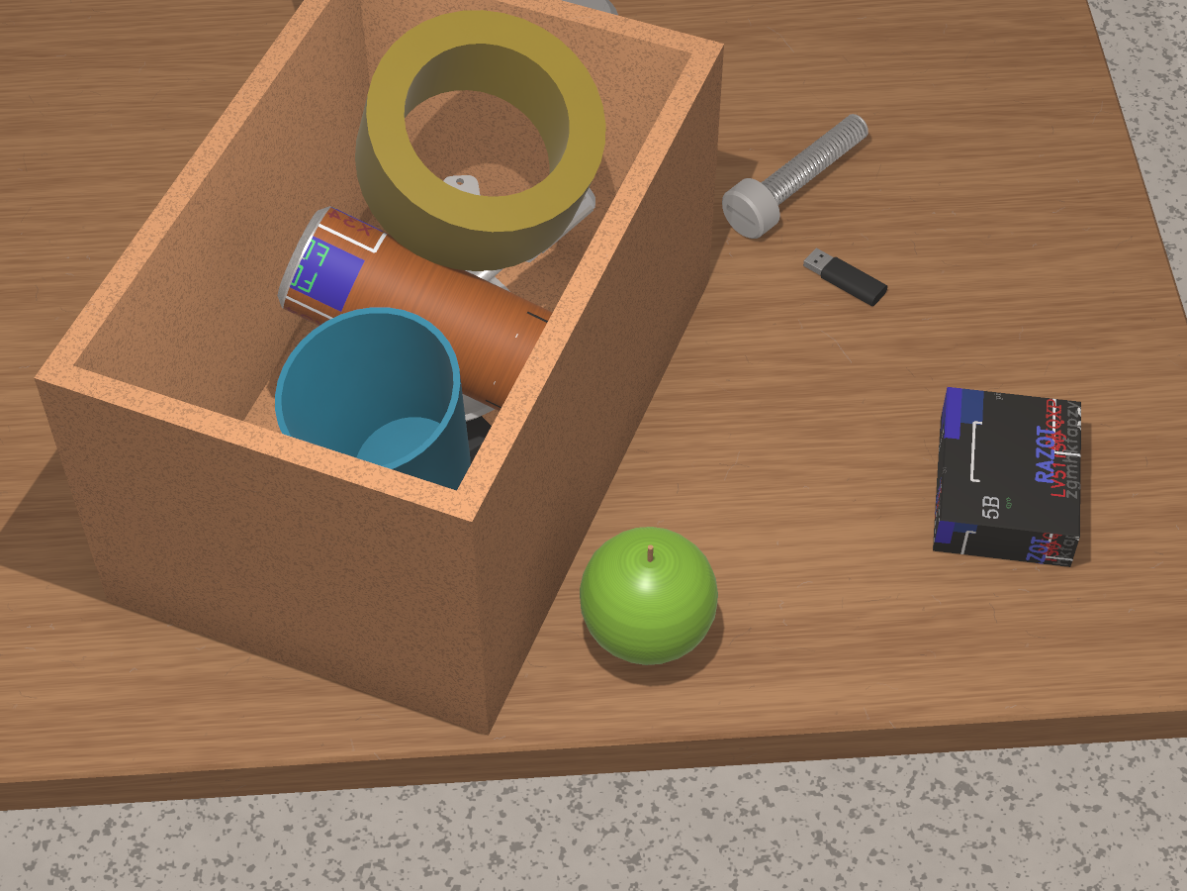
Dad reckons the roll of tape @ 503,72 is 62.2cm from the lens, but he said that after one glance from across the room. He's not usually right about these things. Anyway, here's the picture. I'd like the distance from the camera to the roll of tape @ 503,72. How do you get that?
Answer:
Physical span ≈ 10.8 cm
Edge pixels: (370, 86), (584, 194)
Apparent span = √((584 - 370)² + (194 - 86)²) = 240 px
Focal length ≈ 2150 px
Distance from the camera = focal length · physical span / apparent span = 2150 · 10.8 / 240 = 96.8 cm
